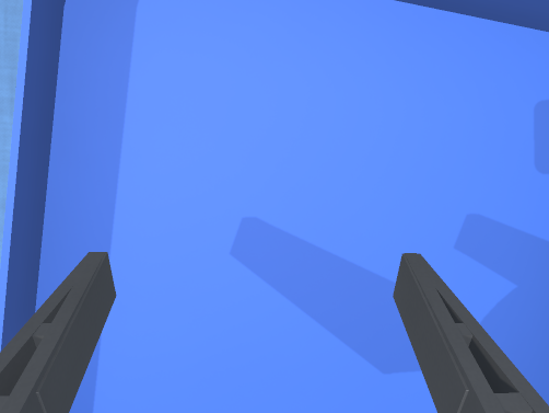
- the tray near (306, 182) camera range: 17.1 cm
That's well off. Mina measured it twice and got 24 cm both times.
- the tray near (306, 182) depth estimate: 24 cm
